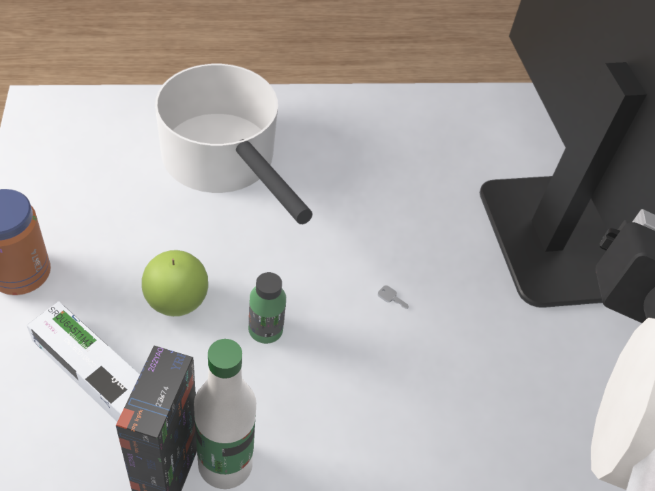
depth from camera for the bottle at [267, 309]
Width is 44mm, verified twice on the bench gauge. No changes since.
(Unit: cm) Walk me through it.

True span = 4.4 cm (given)
Edges: (249, 306), (285, 309)
Apparent span = √((285 − 249)² + (309 − 306)²) = 36 px
Focal length ≈ 780 px
Depth = focal length × true span / apparent span = 780 × 4.4 / 36 = 95.3 cm
